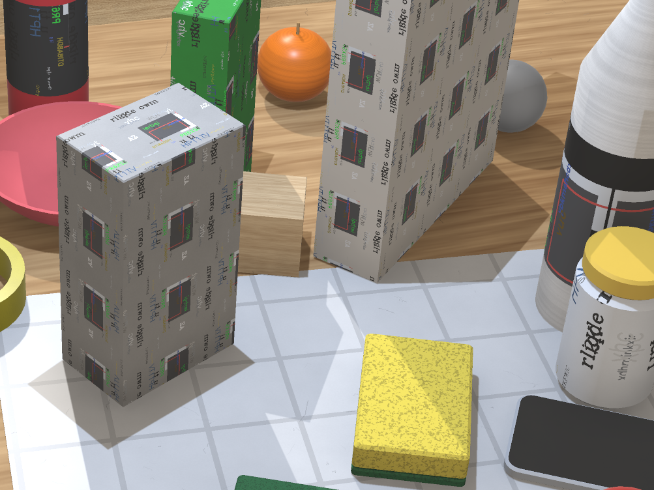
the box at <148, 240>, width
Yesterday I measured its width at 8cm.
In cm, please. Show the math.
True size = 8.0 cm, as given
There's nothing to calculate: the width is 8.0 cm.
